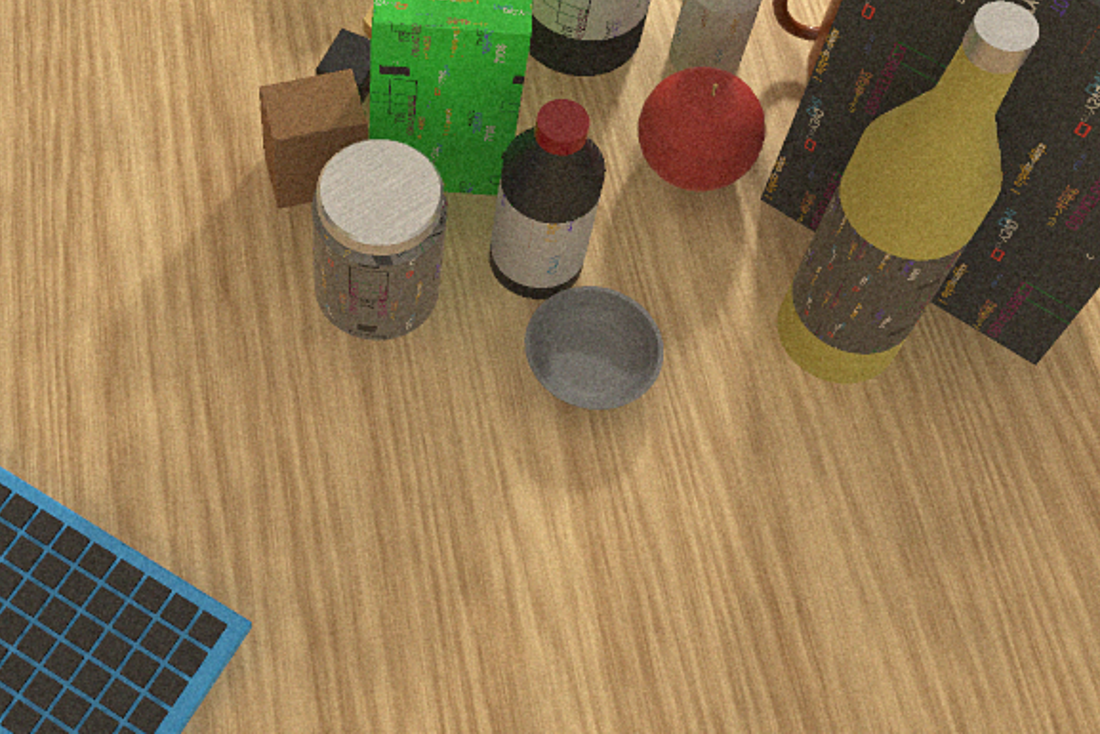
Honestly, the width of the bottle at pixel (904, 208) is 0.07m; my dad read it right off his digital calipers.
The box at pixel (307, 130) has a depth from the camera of 0.96m.
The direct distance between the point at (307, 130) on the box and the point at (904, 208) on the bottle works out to 0.34m.
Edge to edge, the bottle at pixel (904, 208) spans 0.07m.
